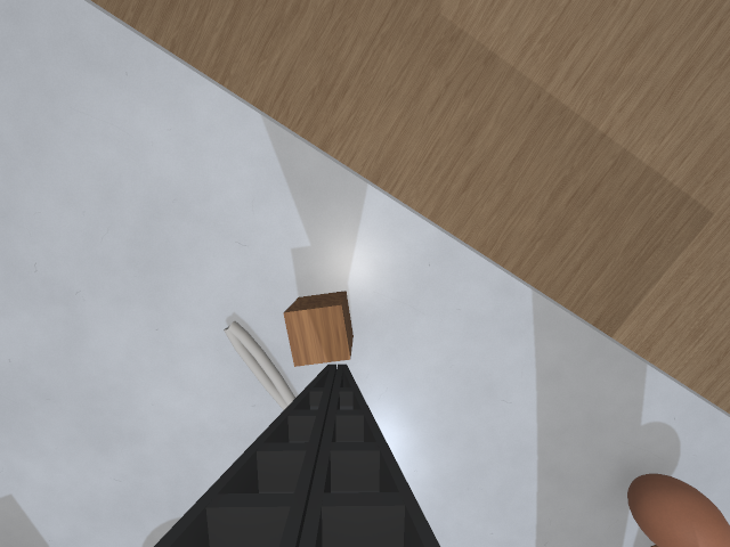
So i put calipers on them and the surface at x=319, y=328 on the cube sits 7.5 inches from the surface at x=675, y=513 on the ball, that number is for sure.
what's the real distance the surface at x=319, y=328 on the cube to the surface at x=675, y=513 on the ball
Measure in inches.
7.5 inches.

